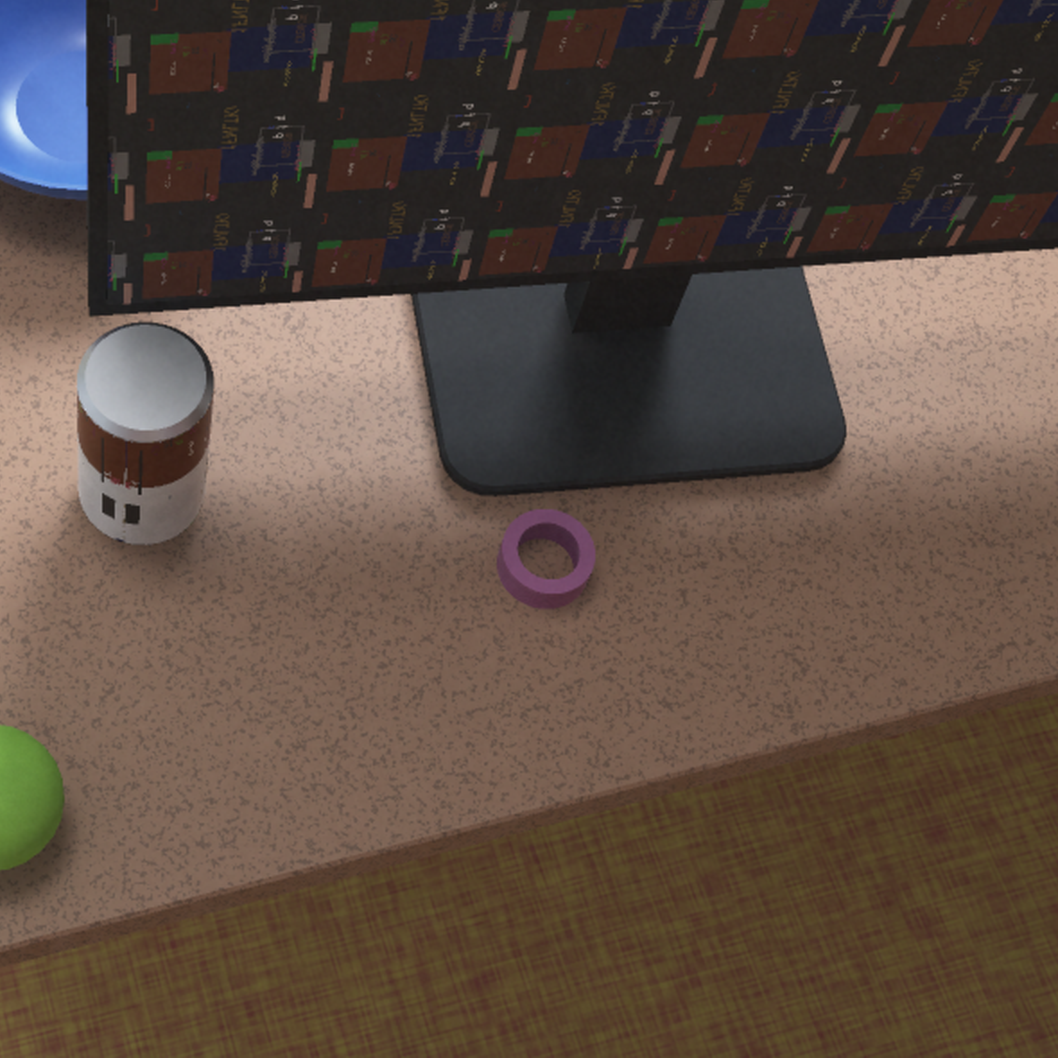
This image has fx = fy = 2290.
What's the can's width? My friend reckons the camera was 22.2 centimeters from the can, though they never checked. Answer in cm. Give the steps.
Distance ~ 109.6 cm
Edges: (78, 433), (208, 433)
Size in the image = 208 - 78 = 130 px
Actual size = distance * size in the image / focal length = 109.6 * 130 / 2290 = 6.2 cm
